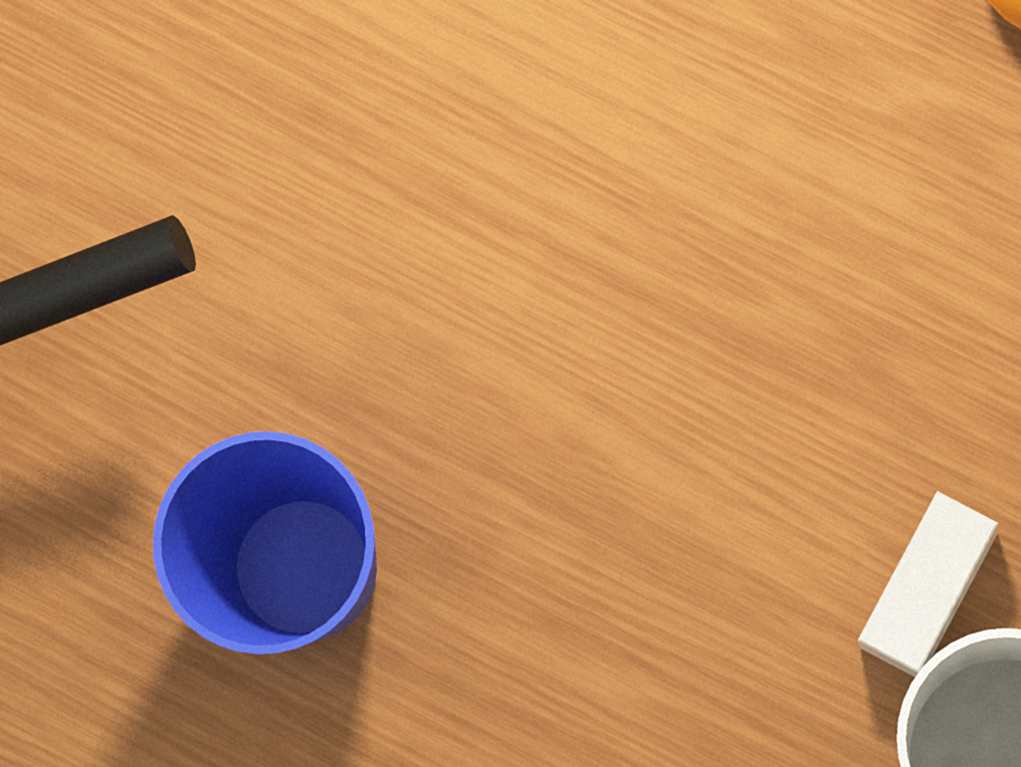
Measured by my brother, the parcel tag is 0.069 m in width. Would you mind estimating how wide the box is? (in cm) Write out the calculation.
Distance ~ 165.0 cm
Edge pixels: (897, 568), (960, 602)
Size in the image = sqrt((960 - 897)**2 + (602 - 568)**2) = 72 px
Focal length ~ 4490 px
True size = distance * size in the image / focal length = 165.0 * 72 / 4490 = 2.6 cm
